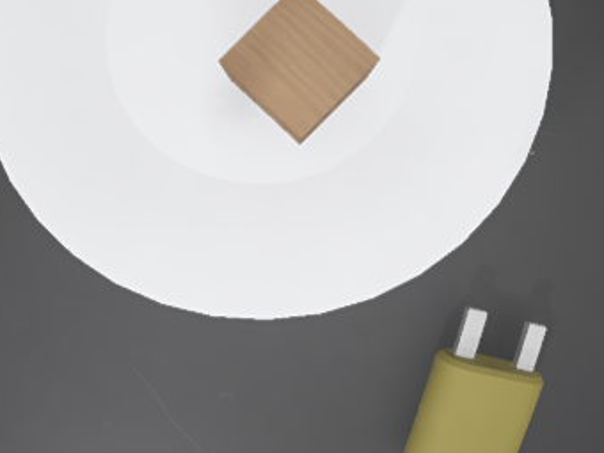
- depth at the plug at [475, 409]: 0.163 metres
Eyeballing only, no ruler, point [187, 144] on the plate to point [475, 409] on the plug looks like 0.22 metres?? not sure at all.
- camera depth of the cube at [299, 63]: 0.14 metres
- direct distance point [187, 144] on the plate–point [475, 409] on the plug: 0.121 metres
